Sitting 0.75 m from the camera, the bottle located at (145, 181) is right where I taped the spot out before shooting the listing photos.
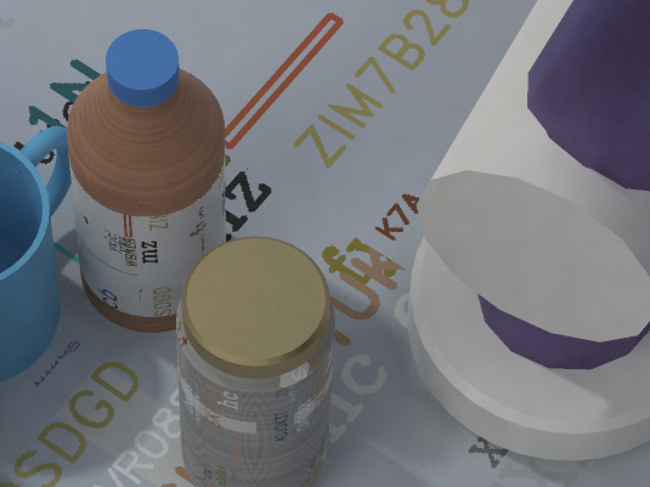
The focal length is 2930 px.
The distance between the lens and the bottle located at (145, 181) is 0.75 m.
